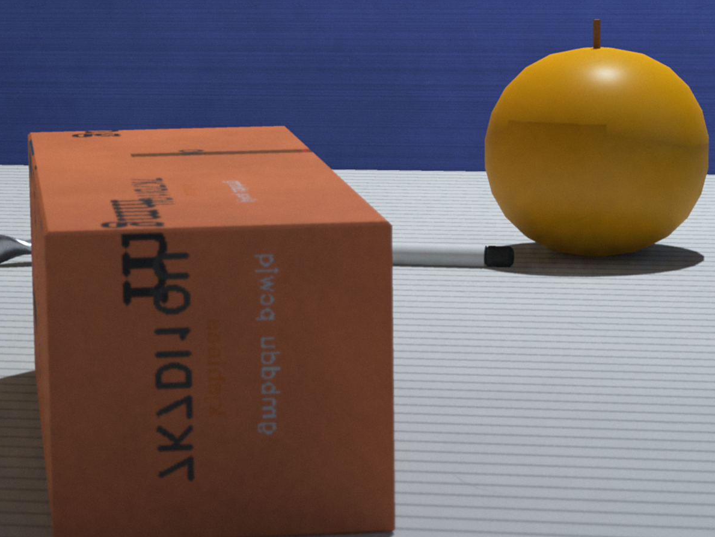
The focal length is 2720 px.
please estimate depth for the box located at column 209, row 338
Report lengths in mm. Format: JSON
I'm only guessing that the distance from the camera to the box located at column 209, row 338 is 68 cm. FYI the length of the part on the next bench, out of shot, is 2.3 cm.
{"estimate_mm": 570}
